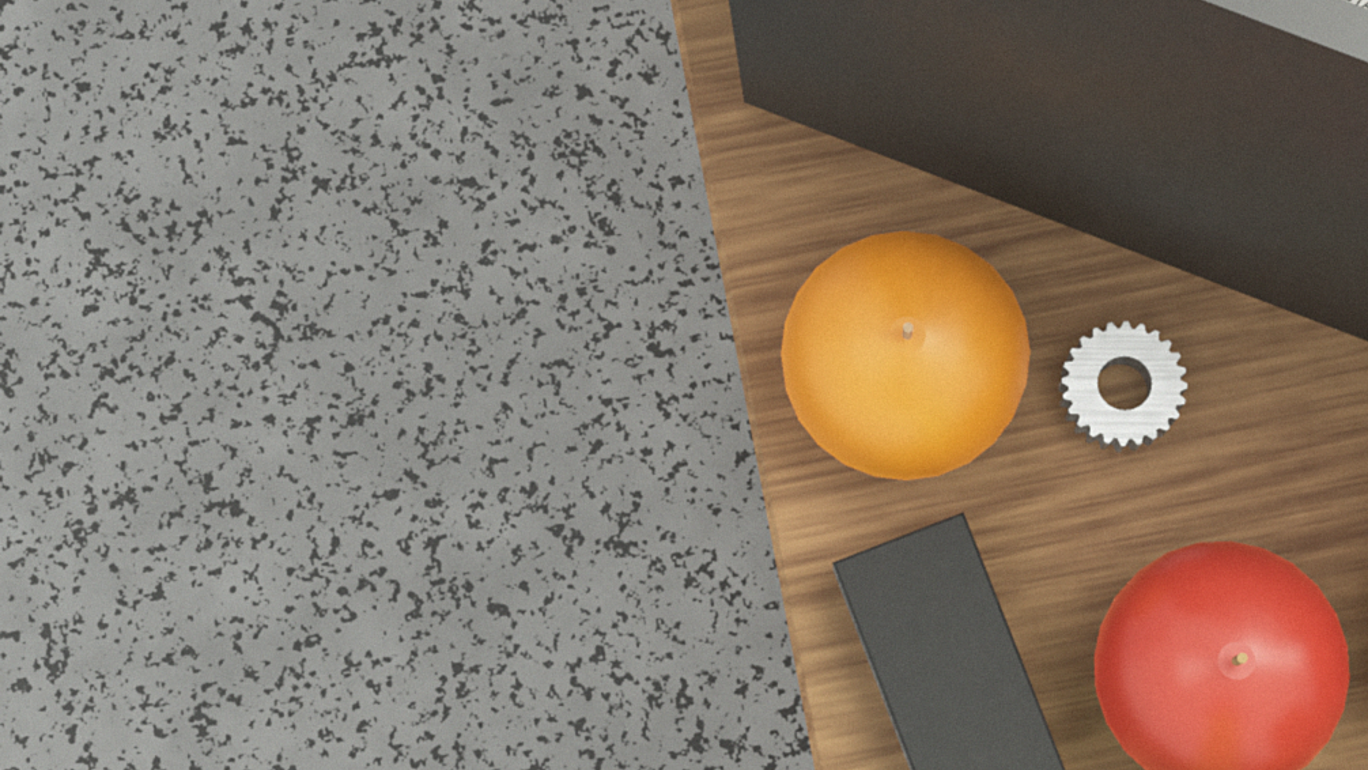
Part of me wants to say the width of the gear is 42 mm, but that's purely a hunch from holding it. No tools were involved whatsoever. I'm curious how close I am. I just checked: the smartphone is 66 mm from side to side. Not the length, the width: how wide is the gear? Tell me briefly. About 31 mm.
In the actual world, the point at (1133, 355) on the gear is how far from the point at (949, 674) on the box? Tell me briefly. Around 98 mm.
